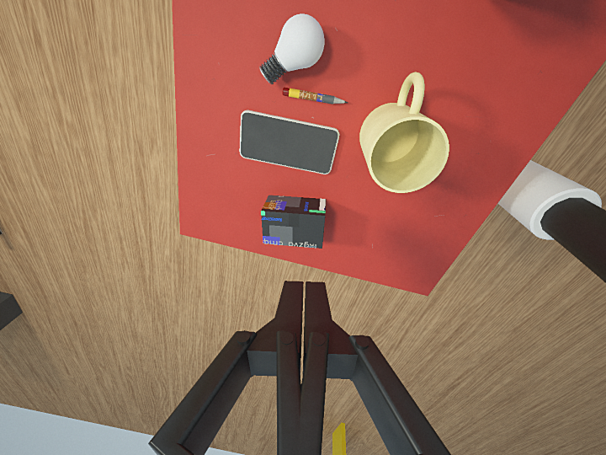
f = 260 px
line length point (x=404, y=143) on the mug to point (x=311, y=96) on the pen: 147 mm
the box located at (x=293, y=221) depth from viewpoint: 394 mm
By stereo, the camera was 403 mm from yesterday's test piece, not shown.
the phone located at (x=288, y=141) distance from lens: 379 mm
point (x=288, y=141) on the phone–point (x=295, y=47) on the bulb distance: 121 mm
